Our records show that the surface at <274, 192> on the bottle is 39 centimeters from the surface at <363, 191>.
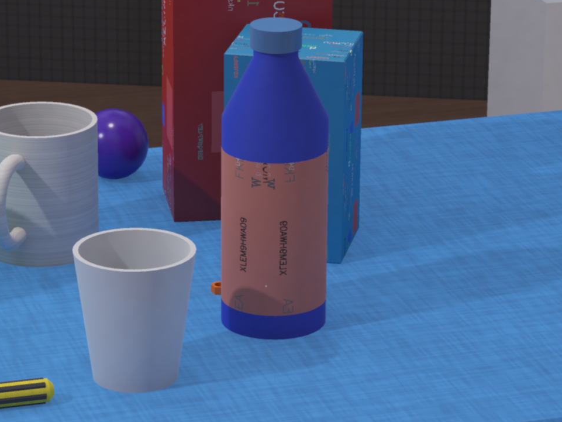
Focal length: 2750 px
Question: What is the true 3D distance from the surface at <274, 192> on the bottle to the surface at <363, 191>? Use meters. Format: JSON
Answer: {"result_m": 0.39}

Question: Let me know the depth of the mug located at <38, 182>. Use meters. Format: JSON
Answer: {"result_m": 2.34}

